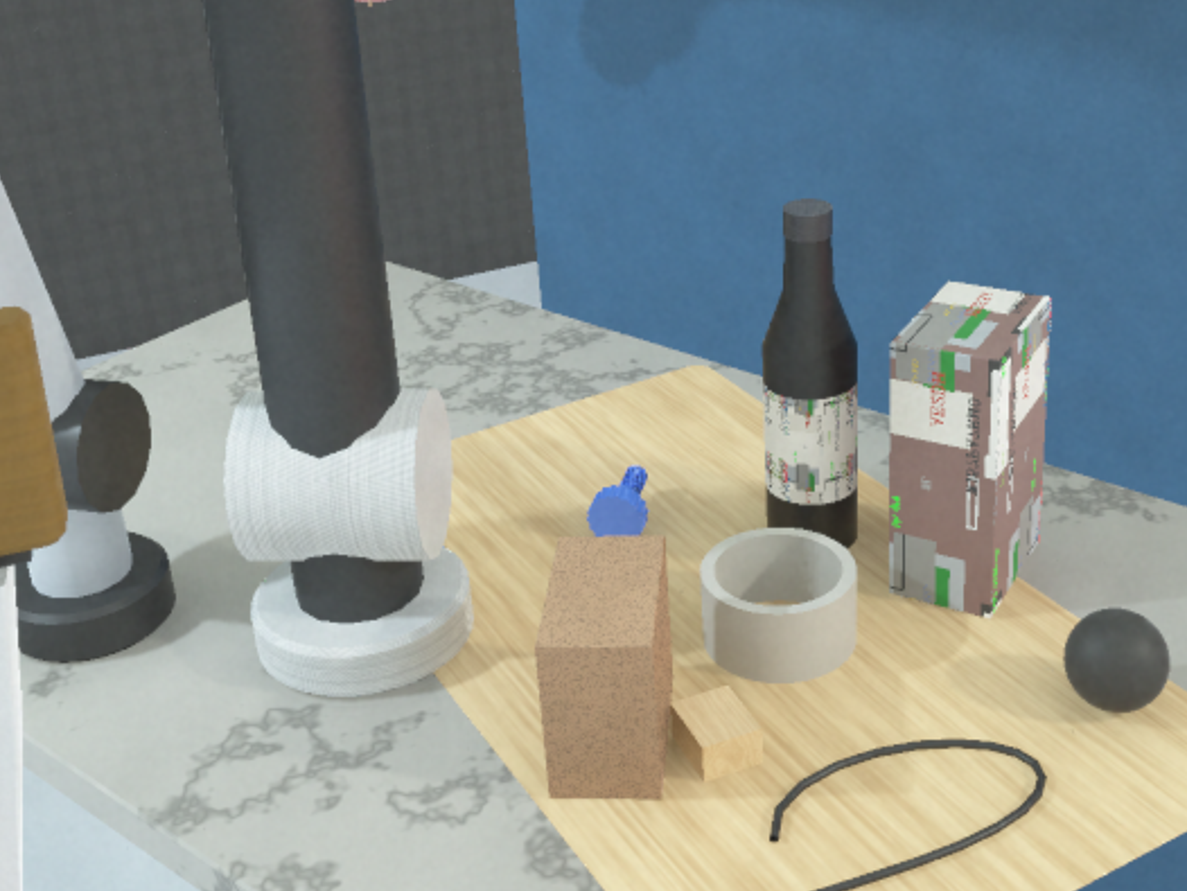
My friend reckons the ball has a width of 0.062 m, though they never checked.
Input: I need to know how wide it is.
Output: About 0.055 m.
